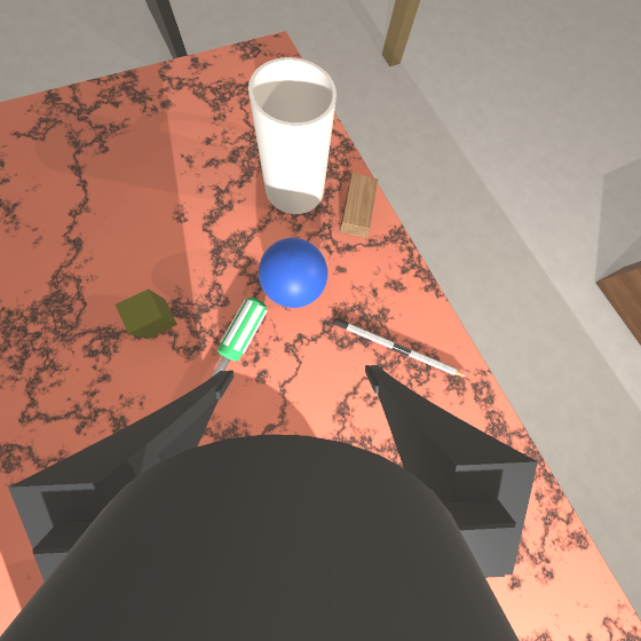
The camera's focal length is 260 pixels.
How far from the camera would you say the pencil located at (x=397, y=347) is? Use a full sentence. The depth of the pencil located at (x=397, y=347) is 275 millimeters.
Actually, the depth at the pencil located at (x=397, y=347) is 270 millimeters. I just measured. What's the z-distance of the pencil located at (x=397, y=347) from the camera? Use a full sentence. The range from the camera to the pencil located at (x=397, y=347) is 270 millimeters.
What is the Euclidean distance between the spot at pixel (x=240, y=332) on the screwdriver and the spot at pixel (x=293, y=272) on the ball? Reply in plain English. Straight-line distance, the spot at pixel (x=240, y=332) on the screwdriver to the spot at pixel (x=293, y=272) on the ball: 77 millimeters.
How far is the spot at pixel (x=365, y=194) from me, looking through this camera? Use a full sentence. Seen from the camera, the spot at pixel (x=365, y=194) lies at a depth of 294 millimeters.
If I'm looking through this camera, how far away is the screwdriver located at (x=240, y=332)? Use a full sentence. The distance from the camera to the screwdriver located at (x=240, y=332) is 245 millimeters.
